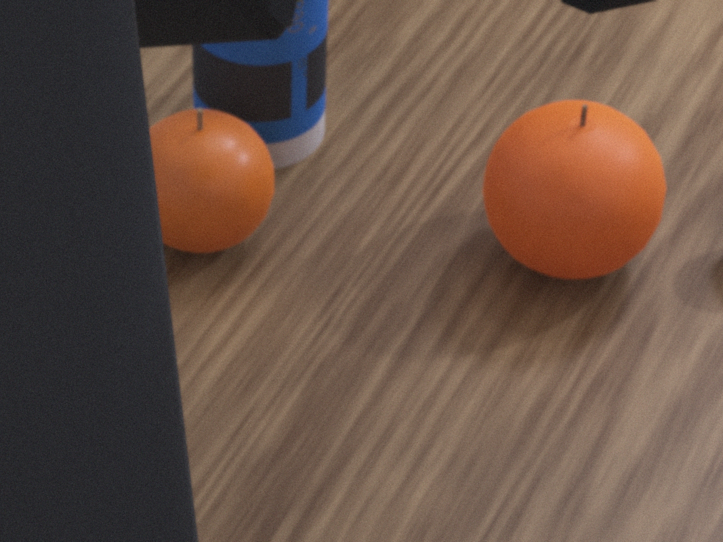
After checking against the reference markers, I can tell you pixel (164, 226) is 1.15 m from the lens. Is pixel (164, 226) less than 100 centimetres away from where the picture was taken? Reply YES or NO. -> NO
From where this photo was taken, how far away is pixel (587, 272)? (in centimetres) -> 114.7
